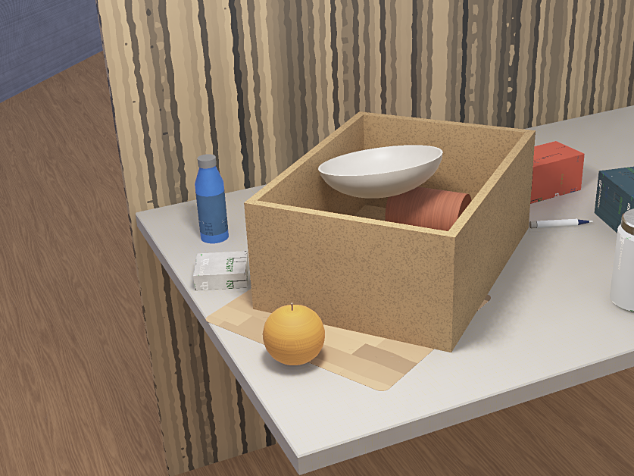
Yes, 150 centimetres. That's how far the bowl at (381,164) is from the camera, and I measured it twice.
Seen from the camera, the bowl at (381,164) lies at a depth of 150 centimetres.
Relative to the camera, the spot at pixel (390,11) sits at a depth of 174.4 centimetres.
